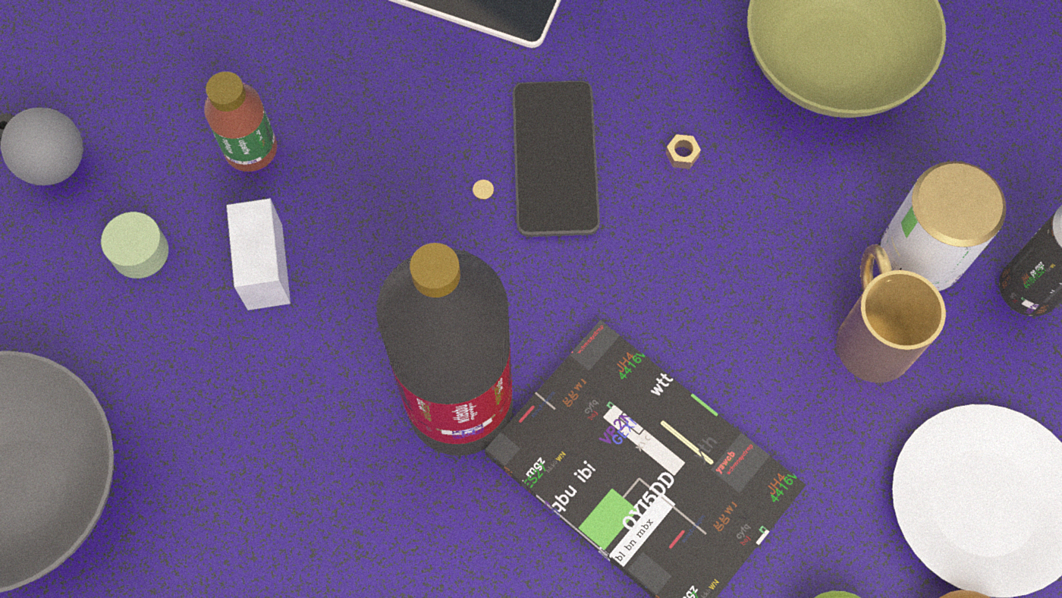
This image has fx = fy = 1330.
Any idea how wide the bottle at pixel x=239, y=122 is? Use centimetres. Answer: My estimate is 4.6 centimeters.
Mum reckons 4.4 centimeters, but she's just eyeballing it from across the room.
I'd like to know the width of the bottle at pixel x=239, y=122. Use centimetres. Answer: About 4.6 centimeters across.
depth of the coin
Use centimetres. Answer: Around 117.2 centimeters.
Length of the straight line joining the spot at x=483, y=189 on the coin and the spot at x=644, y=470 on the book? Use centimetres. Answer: About 28.8 centimeters.
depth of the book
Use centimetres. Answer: I'd estimate 106.9 centimeters.
